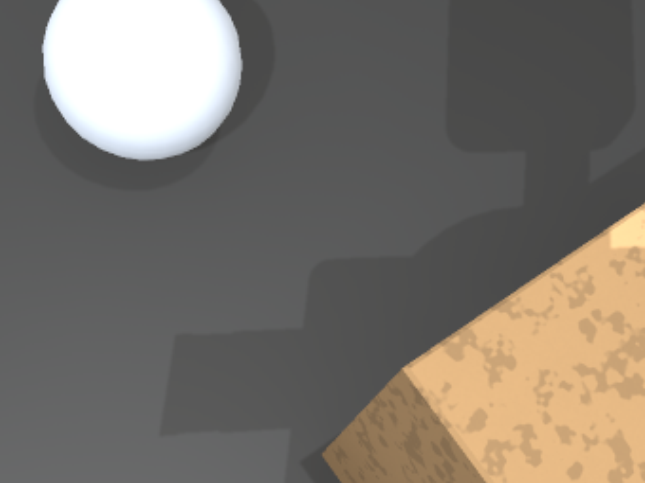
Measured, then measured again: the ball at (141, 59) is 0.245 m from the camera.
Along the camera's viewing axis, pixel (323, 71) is 0.311 m out.
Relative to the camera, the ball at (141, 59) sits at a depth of 0.245 m.
